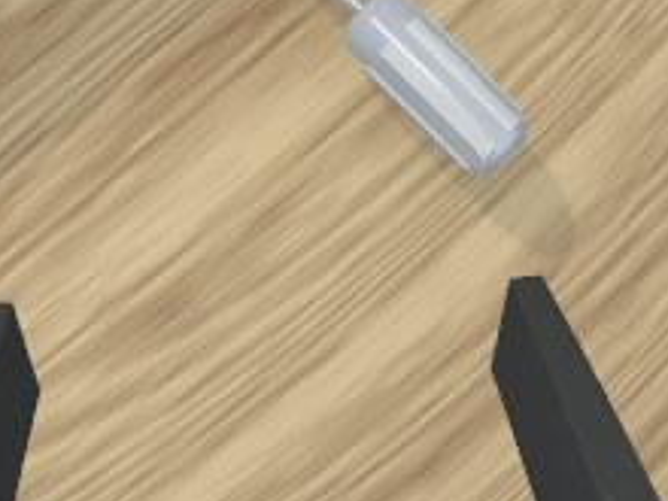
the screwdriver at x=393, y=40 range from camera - 16.7 cm
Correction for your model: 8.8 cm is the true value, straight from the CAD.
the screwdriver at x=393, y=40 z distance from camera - 8.8 cm
